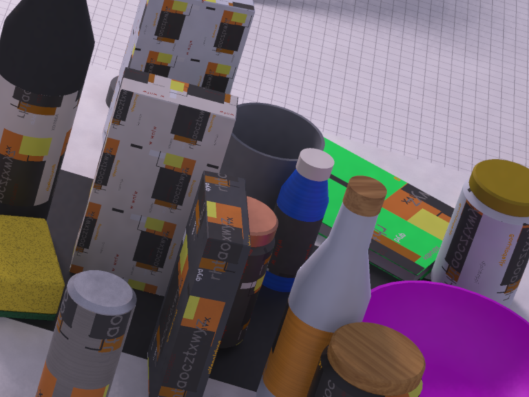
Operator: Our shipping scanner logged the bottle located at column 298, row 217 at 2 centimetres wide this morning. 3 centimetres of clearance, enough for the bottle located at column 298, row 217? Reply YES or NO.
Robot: YES.
